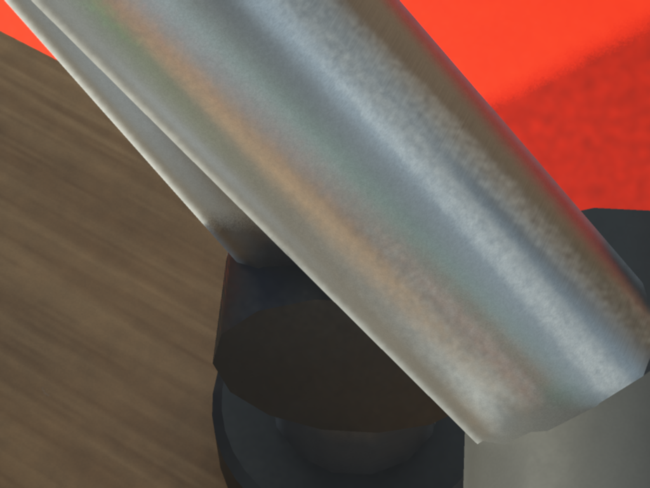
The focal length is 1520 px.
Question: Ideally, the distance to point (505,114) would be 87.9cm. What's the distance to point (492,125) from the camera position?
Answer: around 38.6cm

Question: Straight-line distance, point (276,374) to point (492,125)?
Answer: around 13.3cm

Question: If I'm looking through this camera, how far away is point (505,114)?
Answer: around 164.2cm

